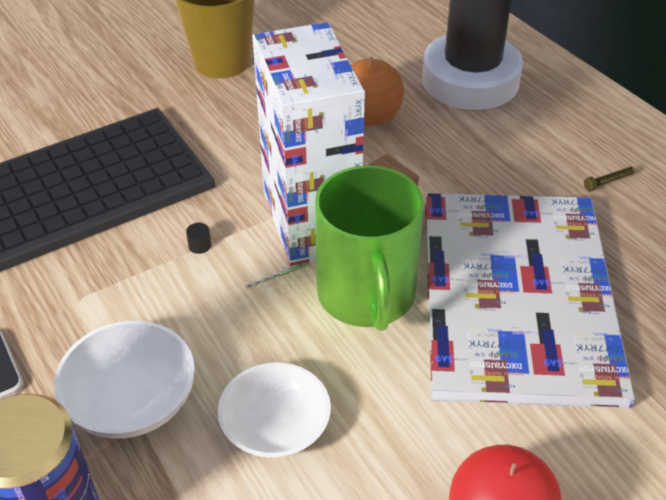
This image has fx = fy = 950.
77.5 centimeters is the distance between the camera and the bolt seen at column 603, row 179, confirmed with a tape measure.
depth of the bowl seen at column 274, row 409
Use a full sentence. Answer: The distance from the camera to the bowl seen at column 274, row 409 is 62.3 centimeters.
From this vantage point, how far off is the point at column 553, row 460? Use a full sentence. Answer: Seen from the camera, the point at column 553, row 460 lies at a depth of 60.1 centimeters.
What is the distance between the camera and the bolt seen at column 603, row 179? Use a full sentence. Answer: The camera sees the bolt seen at column 603, row 179 at a depth of 77.5 centimeters.
